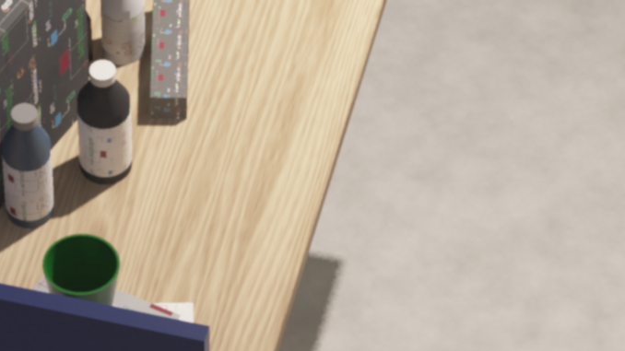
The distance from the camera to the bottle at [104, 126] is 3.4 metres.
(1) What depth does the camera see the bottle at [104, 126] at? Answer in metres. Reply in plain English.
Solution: 3.4 metres.
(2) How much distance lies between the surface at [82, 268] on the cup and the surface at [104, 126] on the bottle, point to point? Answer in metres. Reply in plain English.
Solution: It comes to 0.2 metres.
